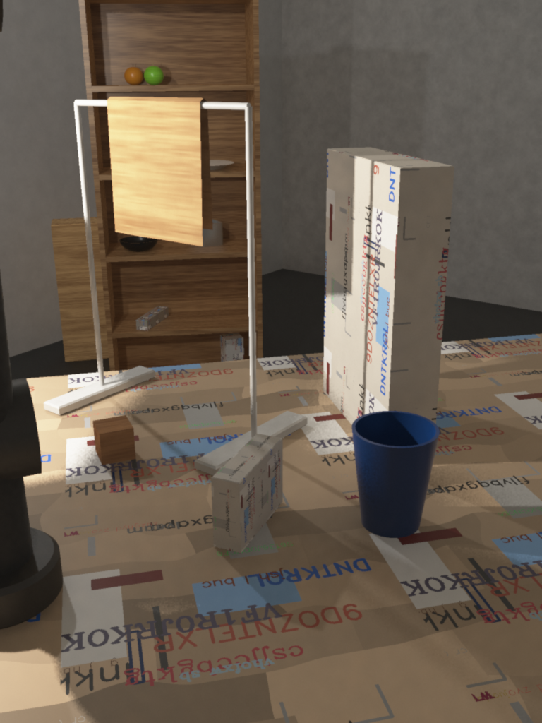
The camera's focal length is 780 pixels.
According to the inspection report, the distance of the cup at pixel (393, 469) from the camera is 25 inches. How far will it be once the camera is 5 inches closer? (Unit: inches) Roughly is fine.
20
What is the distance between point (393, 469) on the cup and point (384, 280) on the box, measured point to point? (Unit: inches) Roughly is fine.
8
